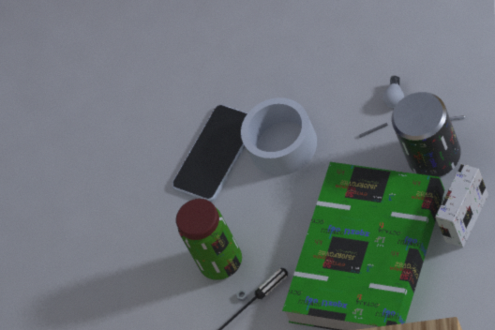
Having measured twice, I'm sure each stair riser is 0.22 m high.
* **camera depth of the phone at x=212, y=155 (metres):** 3.86
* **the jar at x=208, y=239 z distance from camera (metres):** 3.68
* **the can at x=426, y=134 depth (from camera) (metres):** 3.67
